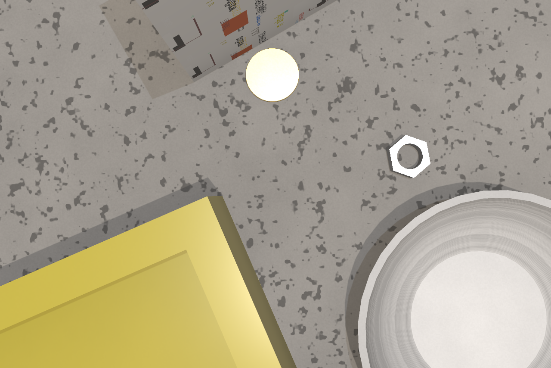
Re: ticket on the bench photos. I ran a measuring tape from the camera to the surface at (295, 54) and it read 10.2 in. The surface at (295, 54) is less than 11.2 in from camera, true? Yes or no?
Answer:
Yes
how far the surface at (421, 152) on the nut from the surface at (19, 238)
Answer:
5.4 in
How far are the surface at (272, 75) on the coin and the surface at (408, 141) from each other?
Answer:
2 in
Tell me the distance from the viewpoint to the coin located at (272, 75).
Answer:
10.1 in
